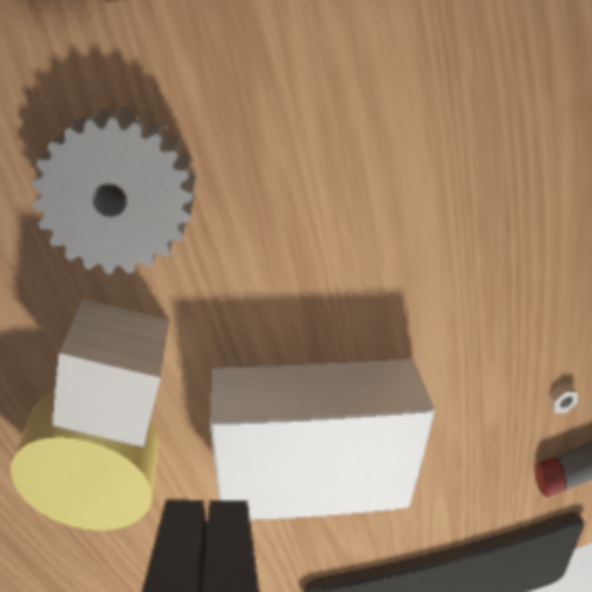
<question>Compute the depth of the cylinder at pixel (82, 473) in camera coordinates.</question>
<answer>15.2 cm</answer>
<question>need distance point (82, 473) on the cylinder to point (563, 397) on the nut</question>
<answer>16.7 cm</answer>
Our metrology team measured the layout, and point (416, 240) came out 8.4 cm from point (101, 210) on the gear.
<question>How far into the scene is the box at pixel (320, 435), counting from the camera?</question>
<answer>14.9 cm</answer>
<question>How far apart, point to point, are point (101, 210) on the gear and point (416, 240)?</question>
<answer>8.4 cm</answer>
